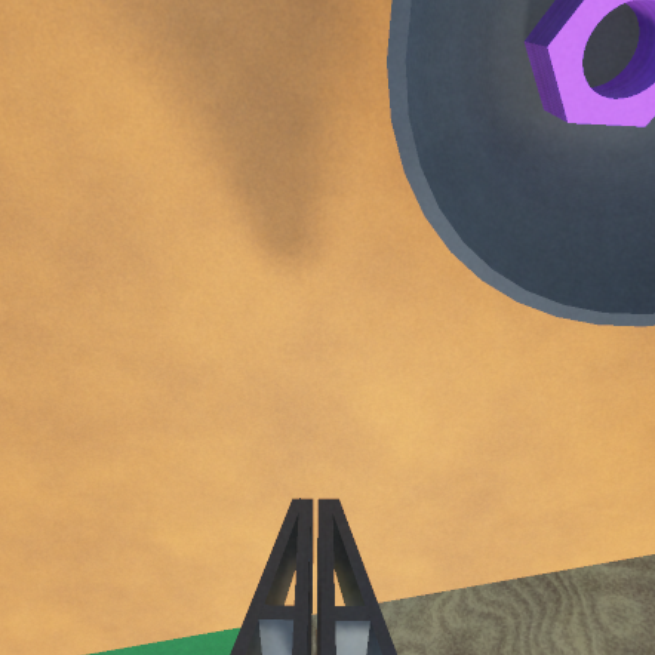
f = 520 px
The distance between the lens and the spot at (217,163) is 12.2 cm.
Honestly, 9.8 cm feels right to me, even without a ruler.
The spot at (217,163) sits 12.2 cm from the camera.
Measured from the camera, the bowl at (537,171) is 11.6 cm away.
